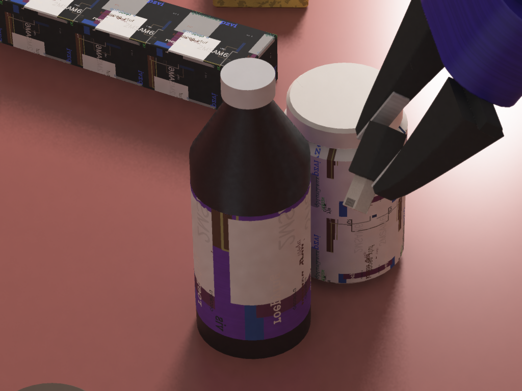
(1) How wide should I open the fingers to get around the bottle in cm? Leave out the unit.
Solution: 6.7
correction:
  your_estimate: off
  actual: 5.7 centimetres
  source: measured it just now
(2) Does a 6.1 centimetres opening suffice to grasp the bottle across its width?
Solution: yes
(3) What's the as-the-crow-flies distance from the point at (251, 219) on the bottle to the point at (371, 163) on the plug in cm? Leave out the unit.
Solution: 22.2
